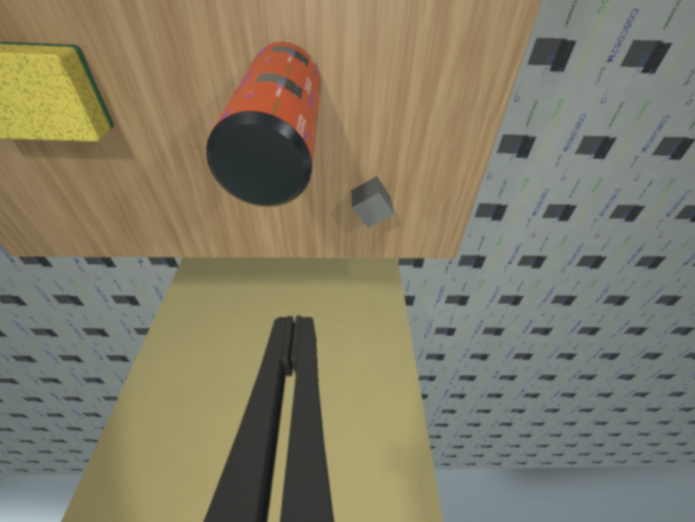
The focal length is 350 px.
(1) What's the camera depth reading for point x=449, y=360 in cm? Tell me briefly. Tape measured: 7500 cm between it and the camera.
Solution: Roughly 233.5 cm. The 7500 cm figure must have the wrong number or unit.
